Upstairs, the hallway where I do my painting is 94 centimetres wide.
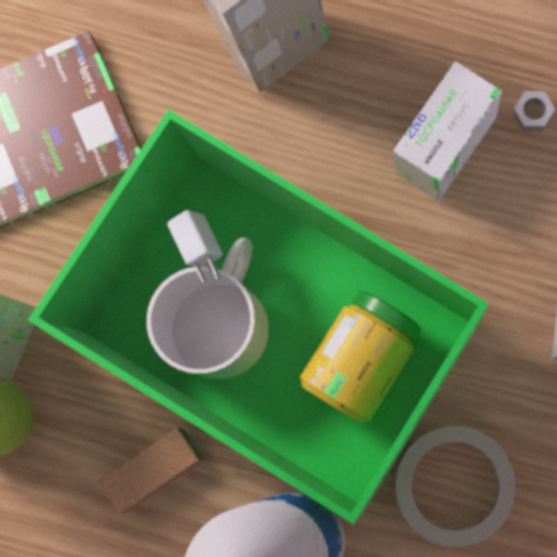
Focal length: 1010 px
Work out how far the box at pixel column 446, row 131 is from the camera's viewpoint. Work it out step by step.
Physical span ≈ 10.9 cm
Endpoints: (411, 182), (482, 79)
Apparent span = √((482 − 411)² + (182 − 79)²) = 125 px
Depth = focal length × physical span / apparent span = 1010 × 10.9 / 125 = 88.1 cm
